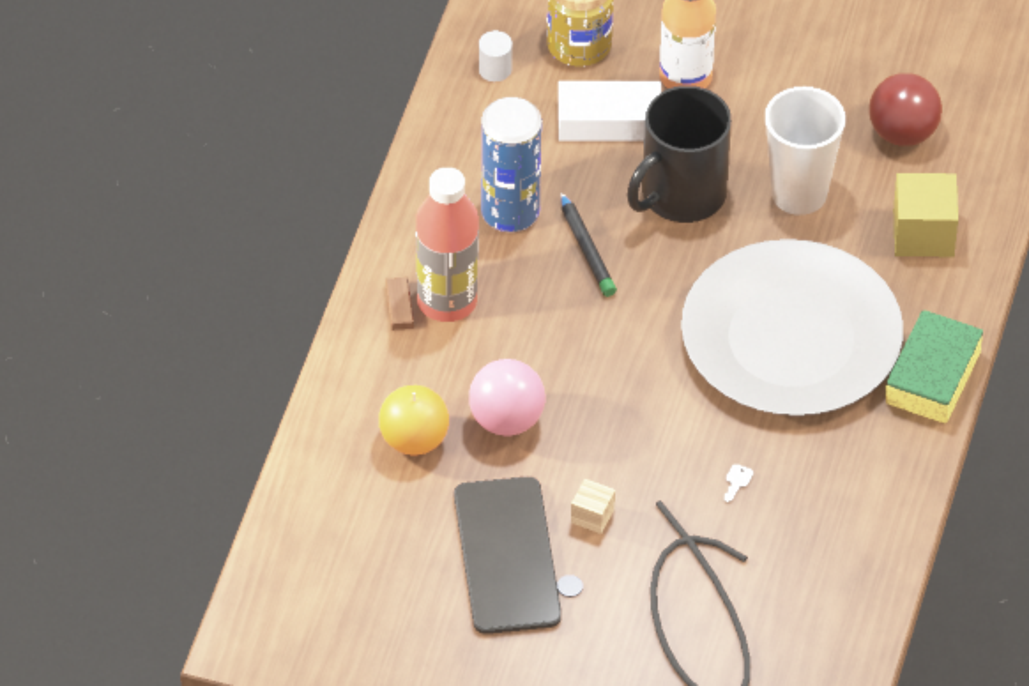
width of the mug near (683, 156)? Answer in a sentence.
The span of the mug near (683, 156) from edge to edge is 0.08 m.
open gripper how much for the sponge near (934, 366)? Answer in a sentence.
The sponge near (934, 366) has a width of 0.06 m.
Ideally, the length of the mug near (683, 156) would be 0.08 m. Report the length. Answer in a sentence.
The longest visible dimension of the mug near (683, 156) is 0.12 m.
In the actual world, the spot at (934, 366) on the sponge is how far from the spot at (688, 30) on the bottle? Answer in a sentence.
The segment joining the spot at (934, 366) on the sponge and the spot at (688, 30) on the bottle has a length of 0.4 m.
